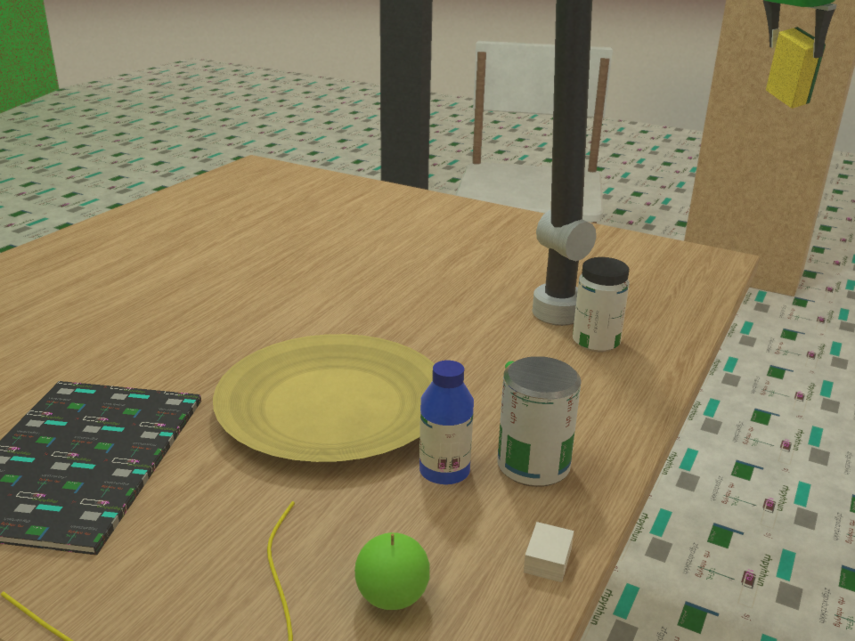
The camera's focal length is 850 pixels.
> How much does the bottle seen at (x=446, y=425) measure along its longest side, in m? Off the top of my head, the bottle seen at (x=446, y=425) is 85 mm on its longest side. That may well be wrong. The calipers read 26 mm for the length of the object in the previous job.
0.124m
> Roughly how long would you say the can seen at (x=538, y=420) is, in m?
0.126m
